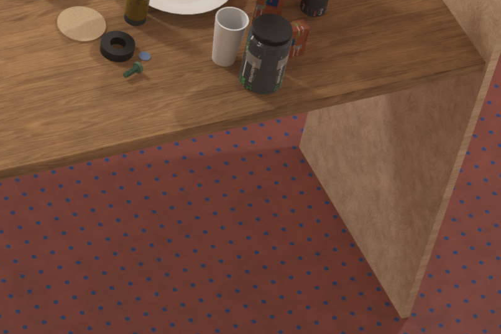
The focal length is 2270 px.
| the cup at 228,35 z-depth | 439cm |
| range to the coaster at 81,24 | 449cm |
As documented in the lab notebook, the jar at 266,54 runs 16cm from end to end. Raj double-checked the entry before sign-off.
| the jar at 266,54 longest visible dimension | 16cm |
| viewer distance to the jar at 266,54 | 433cm |
